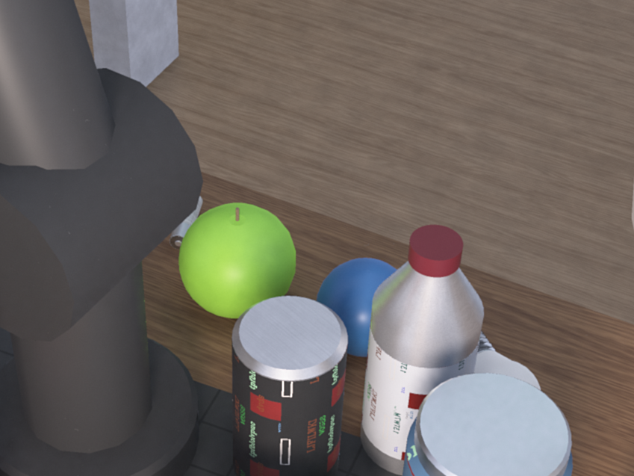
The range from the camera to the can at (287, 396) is 72.8 centimeters.
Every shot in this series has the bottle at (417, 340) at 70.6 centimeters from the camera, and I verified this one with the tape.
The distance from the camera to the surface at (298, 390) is 69.1 centimeters.
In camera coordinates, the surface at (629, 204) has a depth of 206.8 centimeters.
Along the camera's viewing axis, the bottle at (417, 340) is 70.6 centimeters out.
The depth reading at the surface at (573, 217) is 204.1 centimeters.
